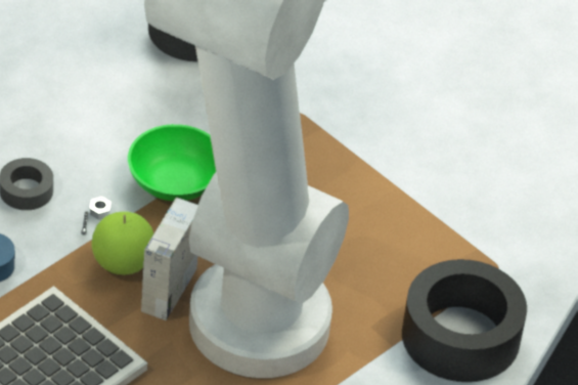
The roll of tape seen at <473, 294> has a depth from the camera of 2.7 metres.
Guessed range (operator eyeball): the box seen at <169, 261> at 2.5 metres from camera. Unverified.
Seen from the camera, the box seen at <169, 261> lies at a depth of 2.6 metres.
